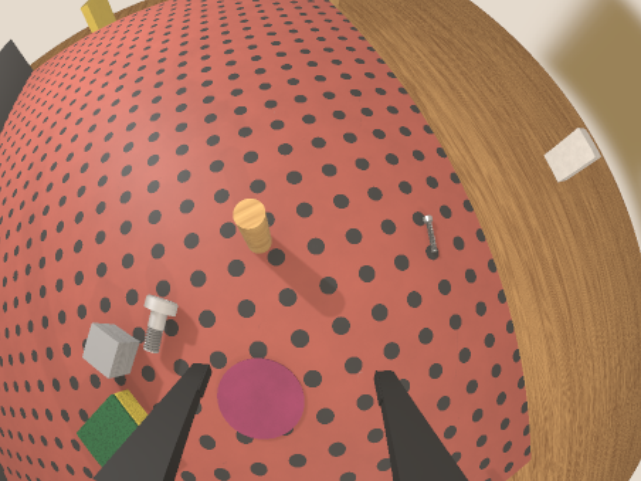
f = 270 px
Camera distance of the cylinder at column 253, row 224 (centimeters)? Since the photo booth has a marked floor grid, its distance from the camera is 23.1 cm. 23.1 cm
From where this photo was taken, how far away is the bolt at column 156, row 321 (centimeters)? 24.4 cm
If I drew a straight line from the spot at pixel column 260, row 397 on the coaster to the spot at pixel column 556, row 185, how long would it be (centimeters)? 265.9 cm
